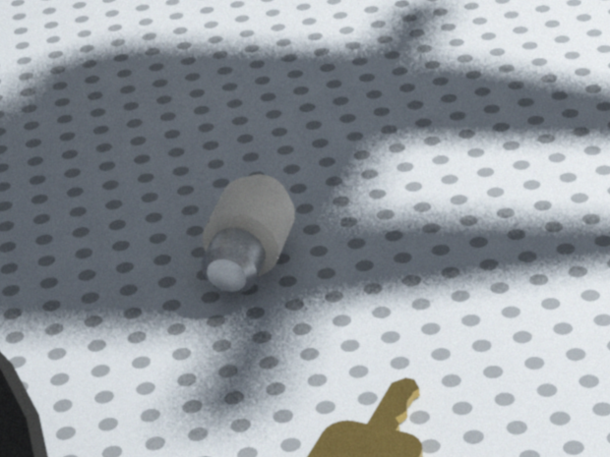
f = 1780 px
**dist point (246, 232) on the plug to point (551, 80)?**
137 millimeters

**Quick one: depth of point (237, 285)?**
500 millimeters

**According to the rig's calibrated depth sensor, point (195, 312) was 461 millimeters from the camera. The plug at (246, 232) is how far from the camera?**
458 millimeters

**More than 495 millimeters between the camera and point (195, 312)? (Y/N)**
N

